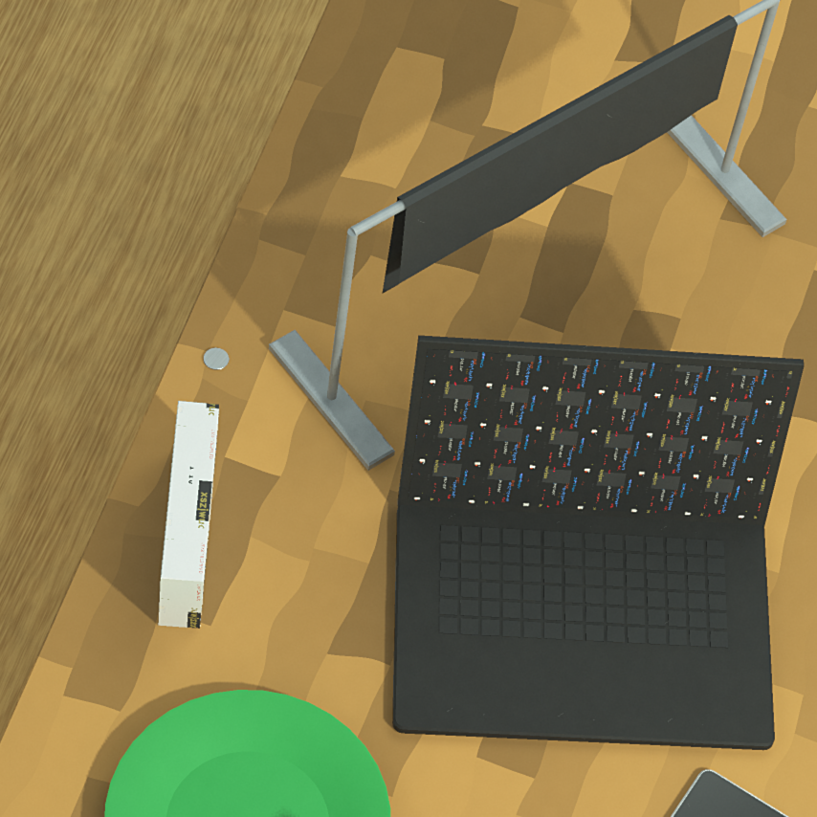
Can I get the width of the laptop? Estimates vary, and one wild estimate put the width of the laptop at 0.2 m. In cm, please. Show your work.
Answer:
Distance from the camera ~ 291.2 cm
Edges: (396, 533), (765, 556)
Size in pixels = sqrt((765 - 396)**2 + (556 - 533)**2) = 370 px
Focal length ~ 3170 px
True size = distance from the camera * size in pixels / focal length = 291.2 * 370 / 3170 = 34.0 cm
